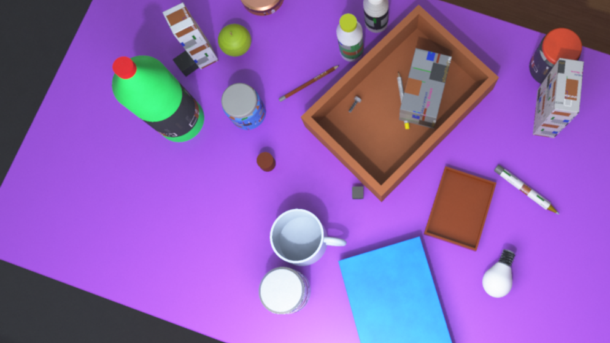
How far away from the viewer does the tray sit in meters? Close to 1.32 m.
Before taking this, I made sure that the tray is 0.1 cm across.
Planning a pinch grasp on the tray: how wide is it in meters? That 0.1 cm doesn't fit this picture. I'd estimate 0.1 m.
